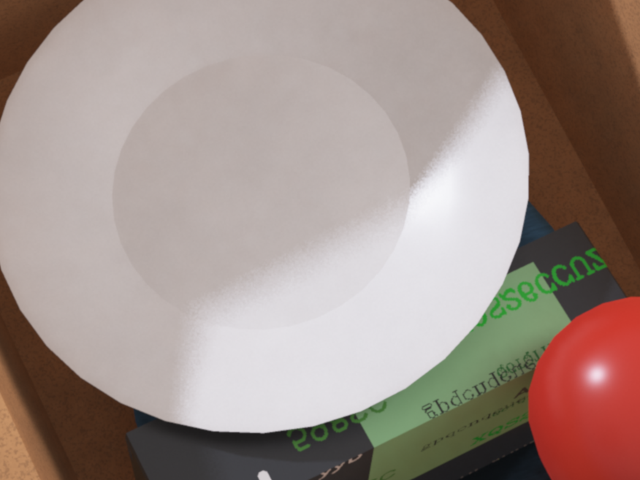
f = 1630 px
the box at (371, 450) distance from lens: 51.3 cm
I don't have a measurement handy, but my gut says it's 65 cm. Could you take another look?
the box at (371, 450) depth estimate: 51.3 cm
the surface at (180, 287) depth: 54.1 cm
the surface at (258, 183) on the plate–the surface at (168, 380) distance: 7.8 cm
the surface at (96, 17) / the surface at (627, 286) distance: 23.6 cm
